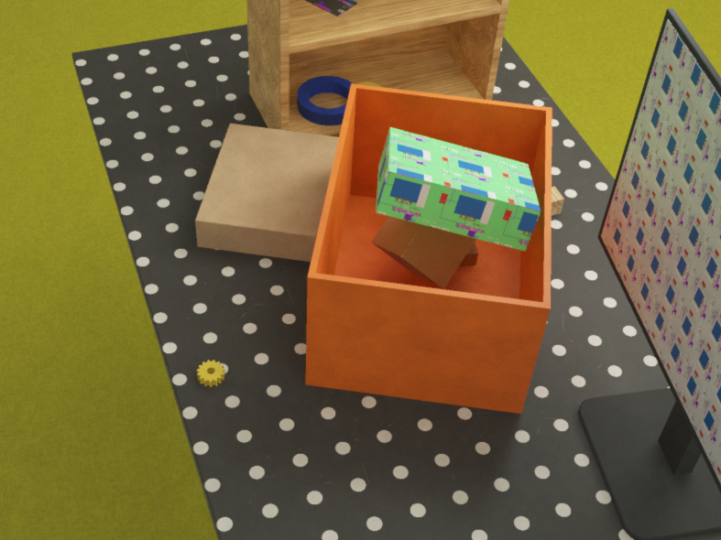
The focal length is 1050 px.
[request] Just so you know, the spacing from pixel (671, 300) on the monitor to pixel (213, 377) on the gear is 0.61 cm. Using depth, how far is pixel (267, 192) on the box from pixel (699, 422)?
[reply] Approximately 0.73 m.
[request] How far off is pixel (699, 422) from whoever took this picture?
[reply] Approximately 1.26 m.
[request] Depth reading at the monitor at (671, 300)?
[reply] Approximately 1.3 m.
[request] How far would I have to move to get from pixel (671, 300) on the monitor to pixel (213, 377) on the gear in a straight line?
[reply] It looks closer to 0.61 m, so I'd double-check that 0.61 cm.
